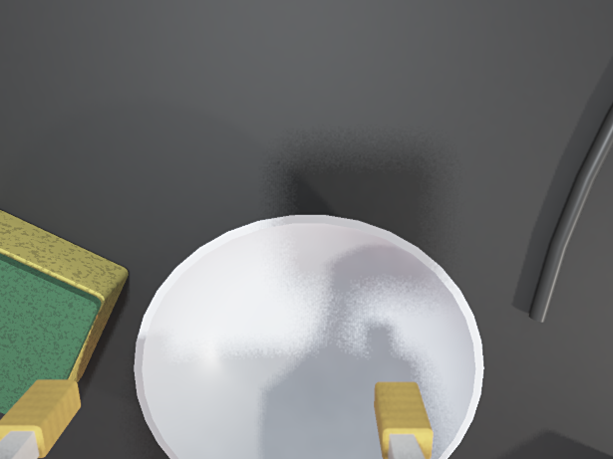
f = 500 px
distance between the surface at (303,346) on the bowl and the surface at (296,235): 0.059 metres
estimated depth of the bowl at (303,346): 0.227 metres
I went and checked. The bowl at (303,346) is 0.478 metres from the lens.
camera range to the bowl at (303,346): 0.478 metres
